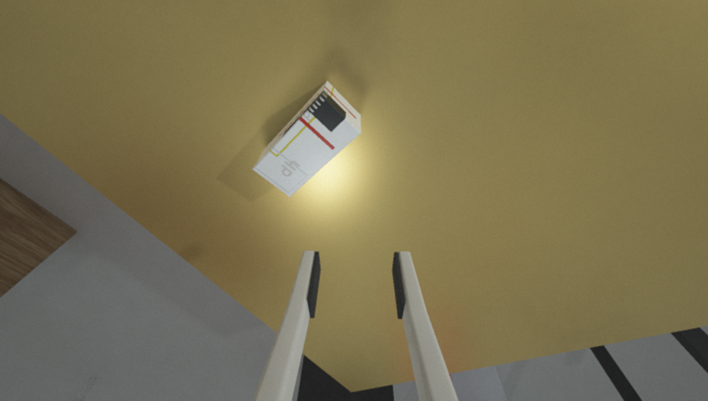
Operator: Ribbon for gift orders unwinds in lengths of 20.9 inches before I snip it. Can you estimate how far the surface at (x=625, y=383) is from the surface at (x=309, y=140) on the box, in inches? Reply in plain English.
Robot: About 59.9 inches apart.
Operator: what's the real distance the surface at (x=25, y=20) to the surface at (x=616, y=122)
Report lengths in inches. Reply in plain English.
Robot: 17.6 inches or so.
